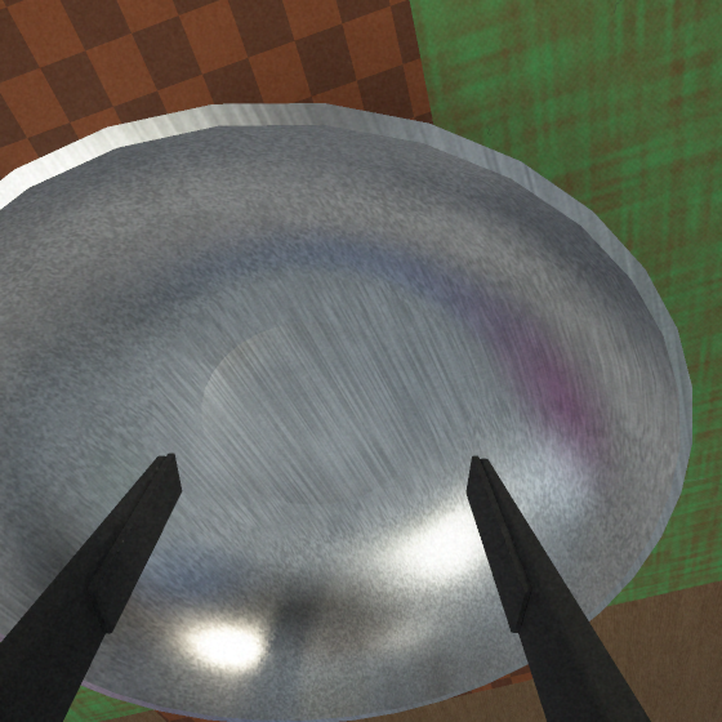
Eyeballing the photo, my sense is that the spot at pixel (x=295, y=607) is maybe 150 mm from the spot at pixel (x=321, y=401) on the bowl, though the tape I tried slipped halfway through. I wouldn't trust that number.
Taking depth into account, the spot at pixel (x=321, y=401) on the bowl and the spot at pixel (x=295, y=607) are 91 mm apart.
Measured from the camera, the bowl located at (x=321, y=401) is 155 mm away.
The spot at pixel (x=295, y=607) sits 180 mm from the camera.
